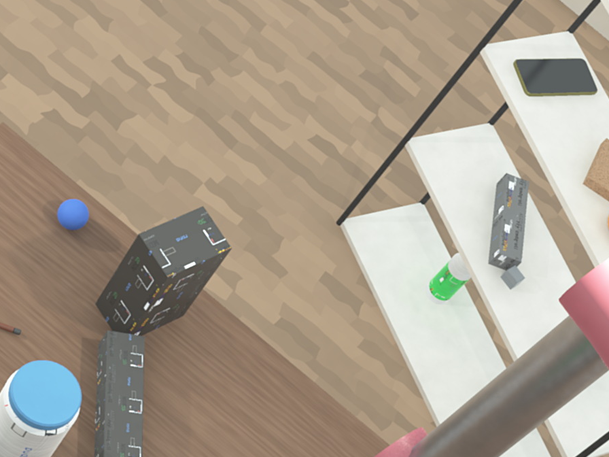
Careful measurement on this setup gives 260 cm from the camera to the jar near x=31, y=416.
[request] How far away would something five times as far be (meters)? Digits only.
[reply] 13
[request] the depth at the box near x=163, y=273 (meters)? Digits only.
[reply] 2.75
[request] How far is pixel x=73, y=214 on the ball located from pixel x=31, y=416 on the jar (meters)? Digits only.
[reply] 0.49
